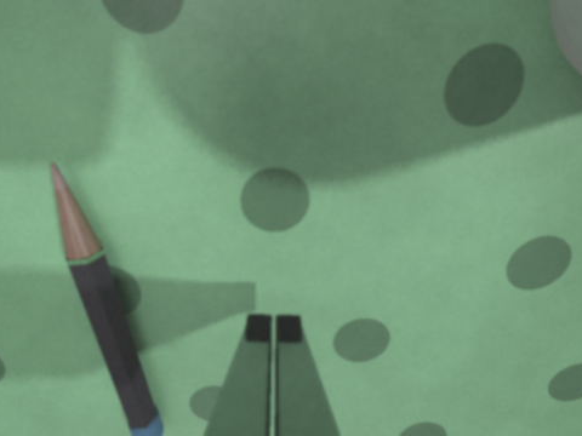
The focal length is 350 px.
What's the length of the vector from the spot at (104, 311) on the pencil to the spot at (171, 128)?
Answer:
51 millimeters
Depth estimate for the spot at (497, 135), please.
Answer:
90 millimeters
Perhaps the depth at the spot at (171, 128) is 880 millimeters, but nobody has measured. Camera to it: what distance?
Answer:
82 millimeters
